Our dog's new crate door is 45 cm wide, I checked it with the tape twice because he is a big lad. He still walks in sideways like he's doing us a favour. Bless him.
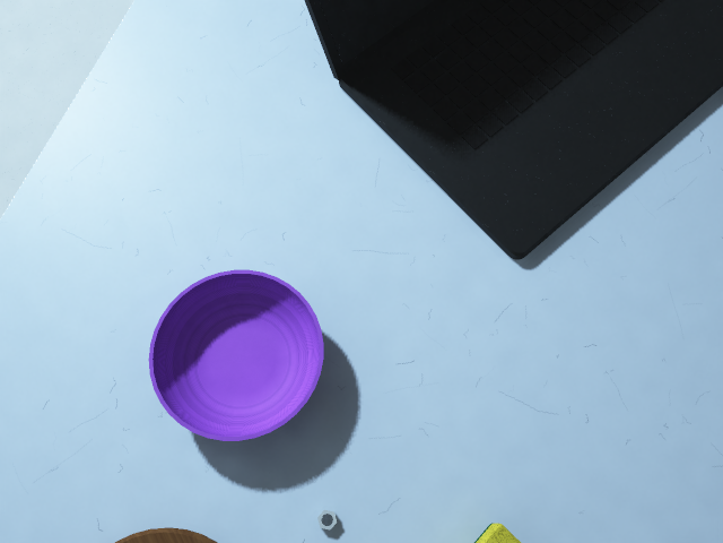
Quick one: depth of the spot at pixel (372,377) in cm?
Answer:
Approximately 54.5 centimetres.
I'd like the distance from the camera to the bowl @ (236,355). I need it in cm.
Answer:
54.7 centimetres from the camera.
